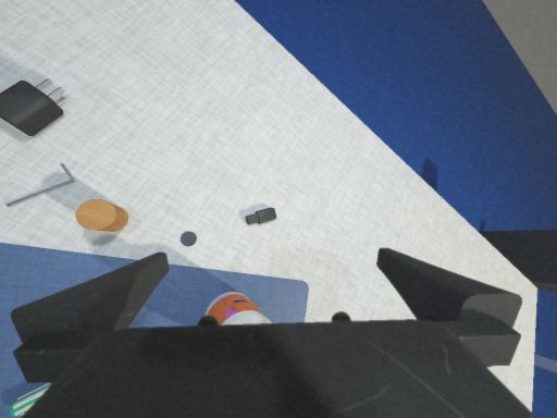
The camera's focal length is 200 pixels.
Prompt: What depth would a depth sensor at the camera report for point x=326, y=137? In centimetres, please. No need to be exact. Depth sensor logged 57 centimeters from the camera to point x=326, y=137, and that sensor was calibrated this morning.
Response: 57 centimeters

